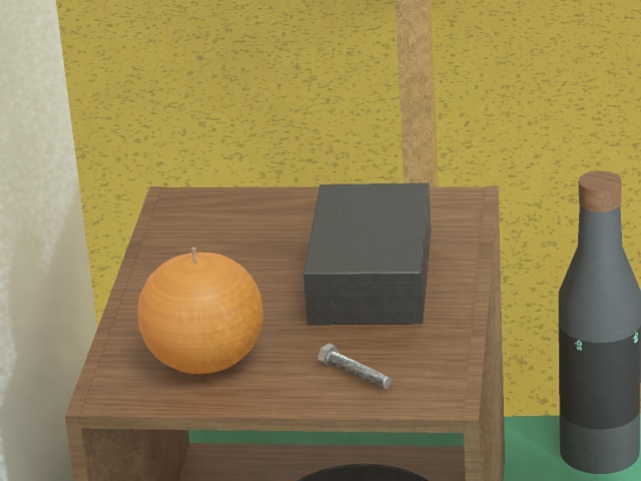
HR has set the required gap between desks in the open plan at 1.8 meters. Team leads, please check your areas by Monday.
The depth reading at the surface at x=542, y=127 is 3.82 meters.
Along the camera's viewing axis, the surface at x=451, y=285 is 1.47 meters out.
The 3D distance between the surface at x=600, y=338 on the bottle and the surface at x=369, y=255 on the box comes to 0.25 meters.
